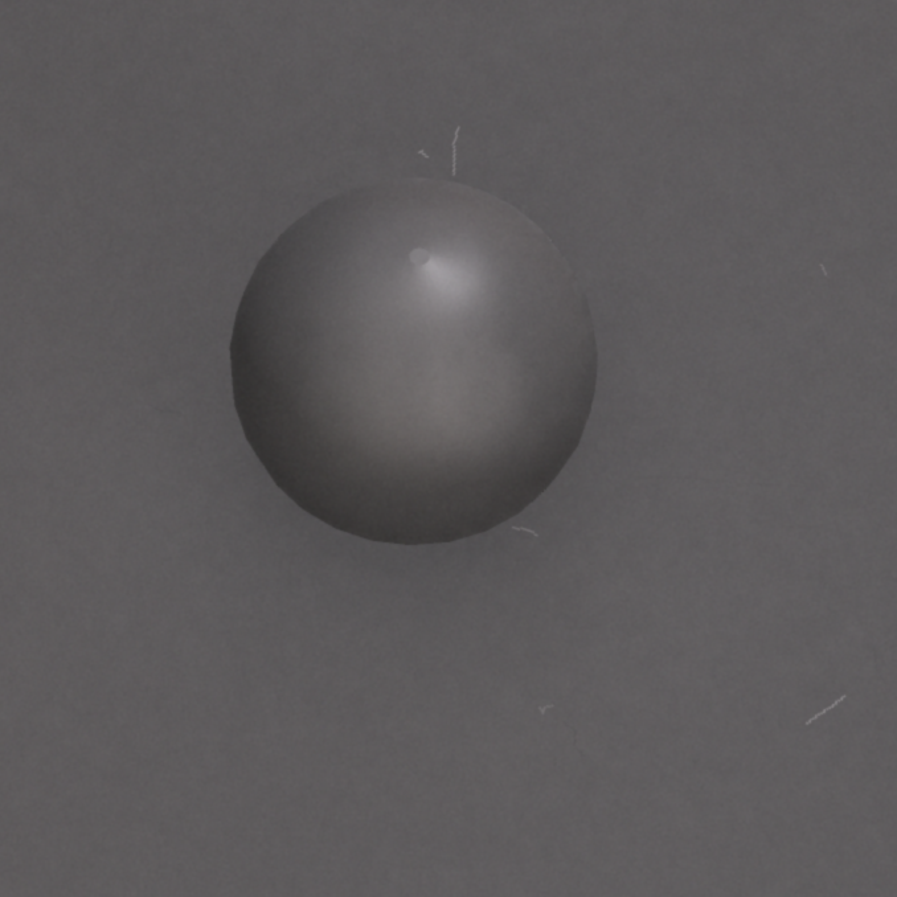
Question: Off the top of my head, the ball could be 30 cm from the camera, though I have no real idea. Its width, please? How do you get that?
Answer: Depth ≈ 35.2 cm
Edges: (230, 361), (597, 361)
Size in the image = 597 - 230 = 367 px
Focal length ≈ 2010 px
Physical size = depth · size in the image / focal length = 35.2 · 367 / 2010 = 6.4 cm
